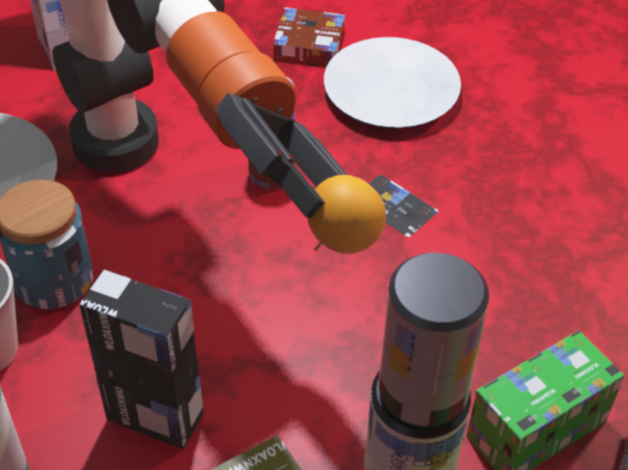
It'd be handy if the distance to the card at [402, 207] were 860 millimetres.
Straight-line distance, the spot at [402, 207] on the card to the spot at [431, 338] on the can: 536 millimetres.
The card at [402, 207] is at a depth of 1229 millimetres.
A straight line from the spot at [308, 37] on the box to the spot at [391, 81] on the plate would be 120 millimetres long.
